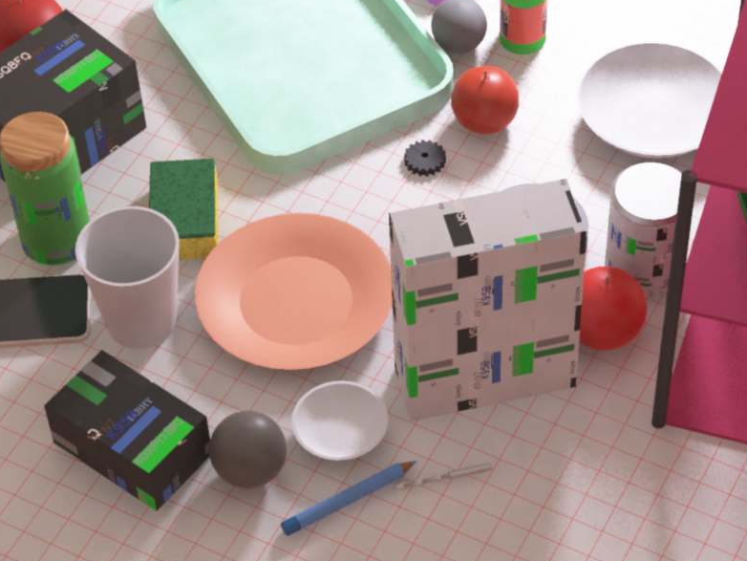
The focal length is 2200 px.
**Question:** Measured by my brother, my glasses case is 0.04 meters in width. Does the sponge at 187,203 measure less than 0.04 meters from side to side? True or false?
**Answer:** false

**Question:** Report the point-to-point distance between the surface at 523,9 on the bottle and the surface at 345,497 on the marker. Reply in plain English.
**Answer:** About 0.56 meters.

